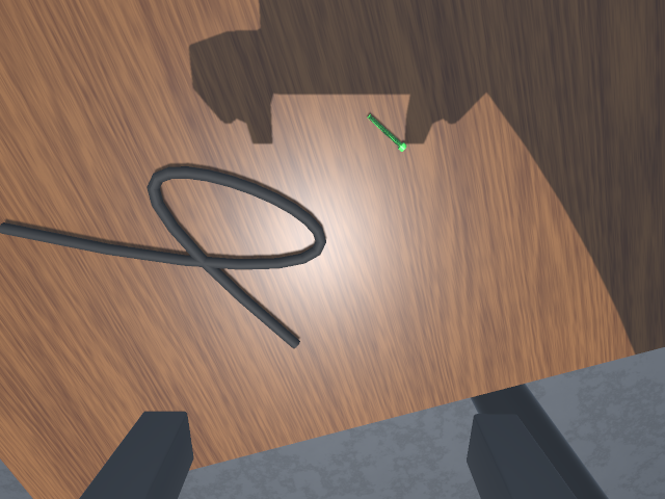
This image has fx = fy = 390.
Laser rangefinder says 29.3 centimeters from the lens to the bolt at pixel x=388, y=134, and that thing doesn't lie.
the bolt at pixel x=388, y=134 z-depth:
29.3 centimeters
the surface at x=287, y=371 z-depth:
37.1 centimeters
